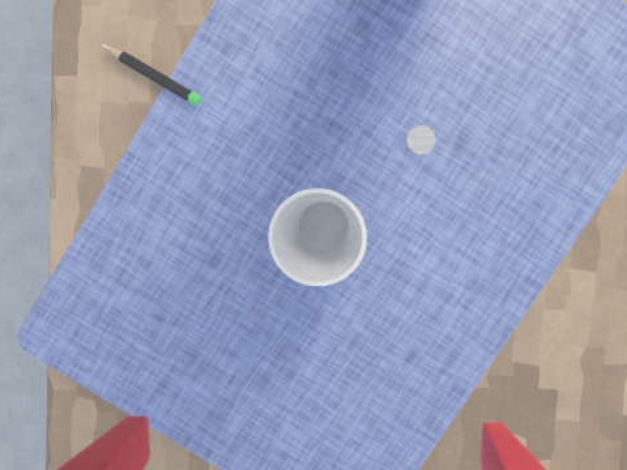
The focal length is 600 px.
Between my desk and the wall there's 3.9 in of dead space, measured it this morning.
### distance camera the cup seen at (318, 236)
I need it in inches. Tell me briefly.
Around 19.9 in.

